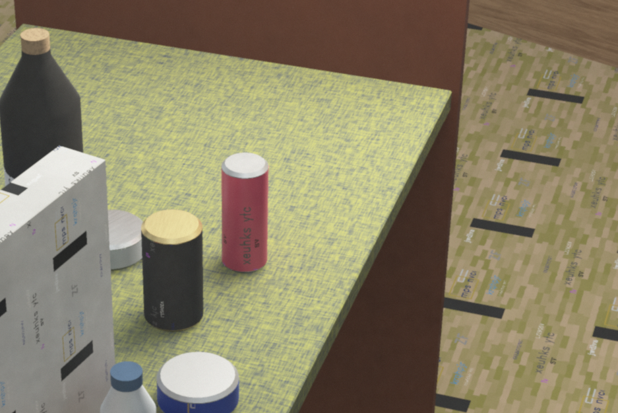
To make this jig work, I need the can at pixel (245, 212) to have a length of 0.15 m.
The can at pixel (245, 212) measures 0.05 m across.
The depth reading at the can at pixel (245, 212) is 1.94 m.
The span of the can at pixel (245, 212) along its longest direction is 0.14 m.
